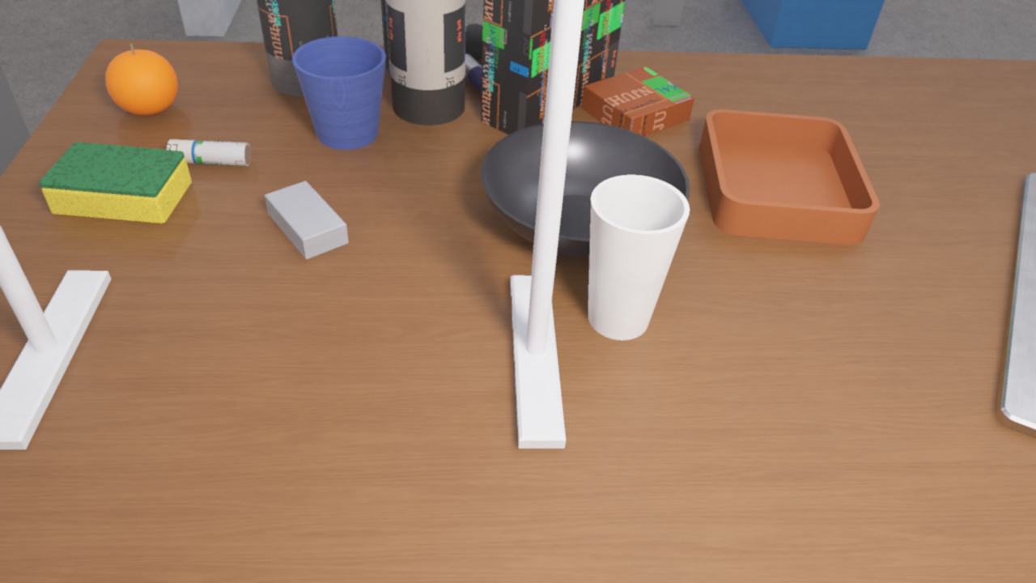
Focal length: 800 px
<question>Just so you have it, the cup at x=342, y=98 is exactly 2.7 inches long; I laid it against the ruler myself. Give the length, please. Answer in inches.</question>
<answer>2.7 inches</answer>
